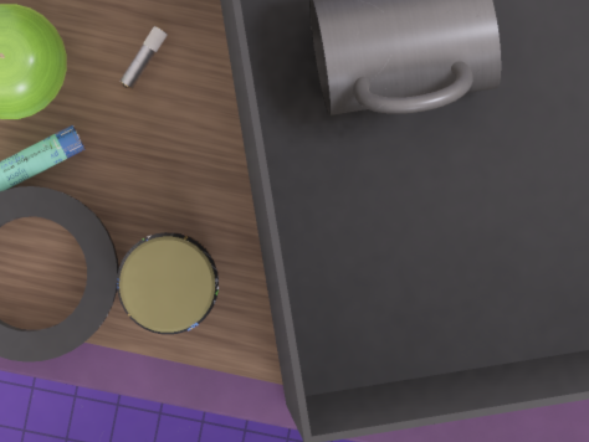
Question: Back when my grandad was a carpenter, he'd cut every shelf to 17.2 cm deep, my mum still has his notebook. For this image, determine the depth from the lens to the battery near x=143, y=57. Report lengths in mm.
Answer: Approximately 1154 millimetres.

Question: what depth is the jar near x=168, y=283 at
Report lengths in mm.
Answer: 1052 millimetres, roughly.

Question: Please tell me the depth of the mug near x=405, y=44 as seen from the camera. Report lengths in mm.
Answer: Its depth is about 1094 millimetres.

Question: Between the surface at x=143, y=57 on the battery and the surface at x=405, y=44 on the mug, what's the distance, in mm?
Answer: Roughly 181 millimetres in a straight line.

